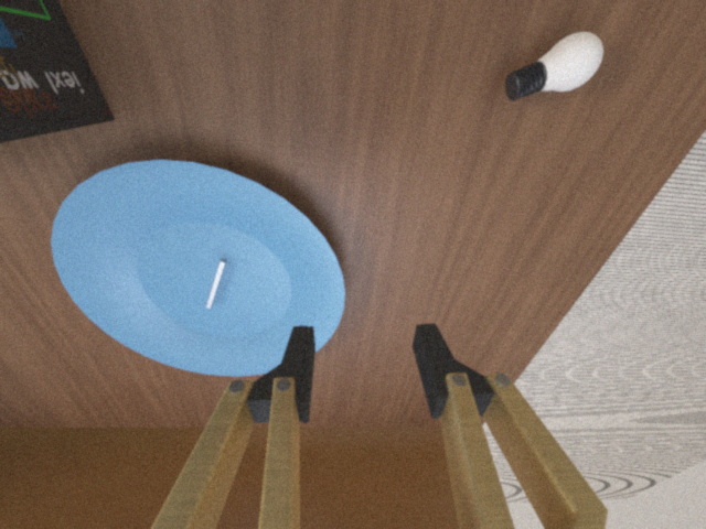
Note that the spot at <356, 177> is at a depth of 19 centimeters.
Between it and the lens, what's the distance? The camera is 19 centimeters from the spot at <356, 177>.
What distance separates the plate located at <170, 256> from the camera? It's 21 centimeters away.
